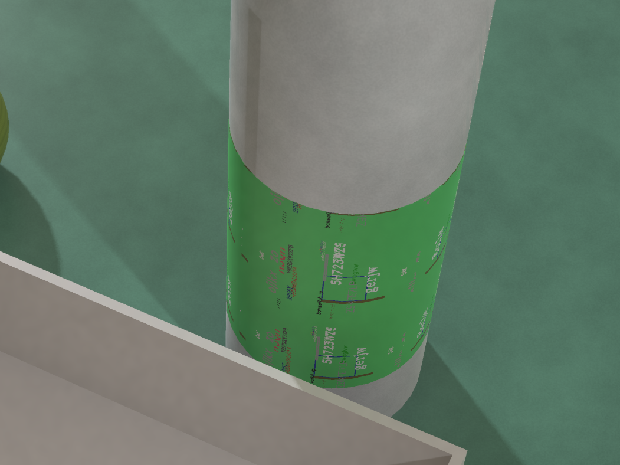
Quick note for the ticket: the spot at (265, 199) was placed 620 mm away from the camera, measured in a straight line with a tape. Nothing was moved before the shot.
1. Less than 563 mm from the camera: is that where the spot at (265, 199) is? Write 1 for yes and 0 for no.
0
